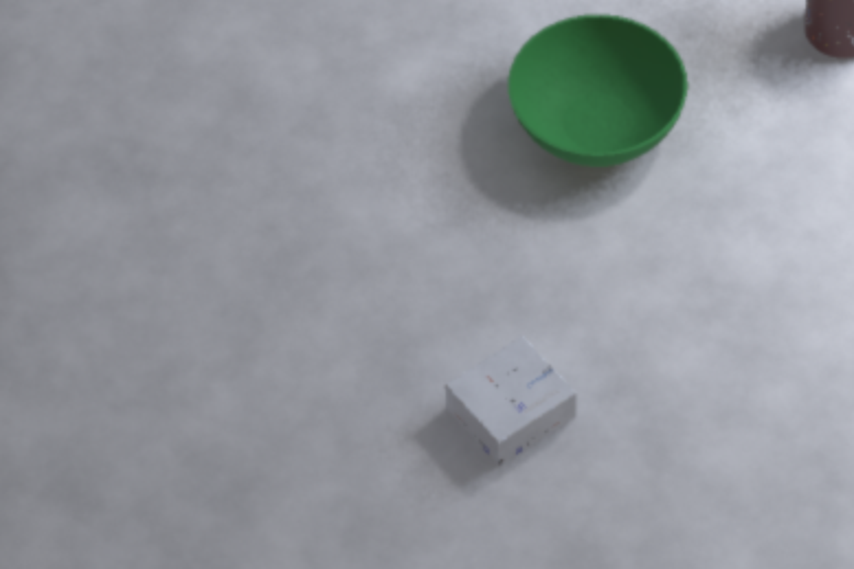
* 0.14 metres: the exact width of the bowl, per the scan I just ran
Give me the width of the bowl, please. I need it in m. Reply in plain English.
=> 0.14 metres
